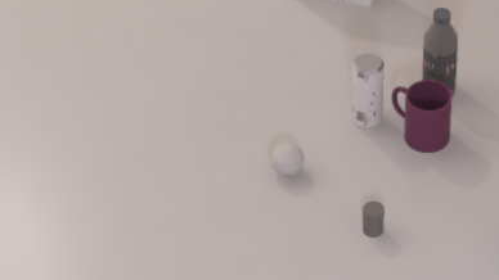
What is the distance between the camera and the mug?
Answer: Roughly 17.4 feet from the viewpoint.
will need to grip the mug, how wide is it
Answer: Around 0.3 feet across.
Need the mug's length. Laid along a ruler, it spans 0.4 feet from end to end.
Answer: 0.4 feet end to end.
